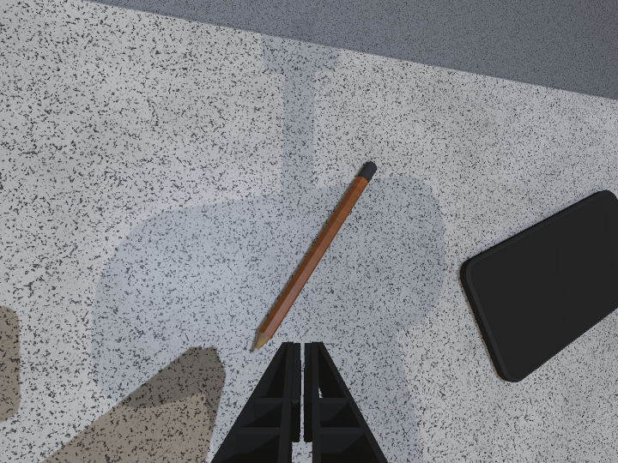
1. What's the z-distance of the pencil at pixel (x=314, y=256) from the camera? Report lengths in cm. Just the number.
21.2
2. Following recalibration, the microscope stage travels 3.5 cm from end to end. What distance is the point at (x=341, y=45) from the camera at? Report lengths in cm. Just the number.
137.9
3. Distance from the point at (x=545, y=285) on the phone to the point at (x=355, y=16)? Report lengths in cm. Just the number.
136.8
